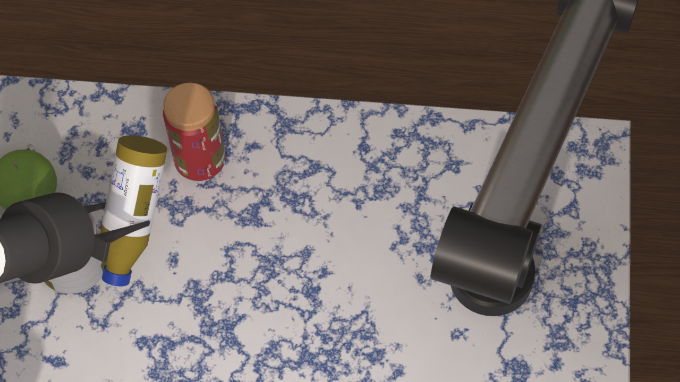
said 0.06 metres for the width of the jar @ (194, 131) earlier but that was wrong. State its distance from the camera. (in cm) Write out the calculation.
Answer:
Actual size ≈ 6.3 cm
Edges: (168, 137), (220, 125)
Size in the image = √((220 - 168)² + (137 - 125)²) = 53 px
Focal length ≈ 1470 px
Depth = focal length × actual size / size in the image = 1470 × 6.3 / 53 = 174.7 cm
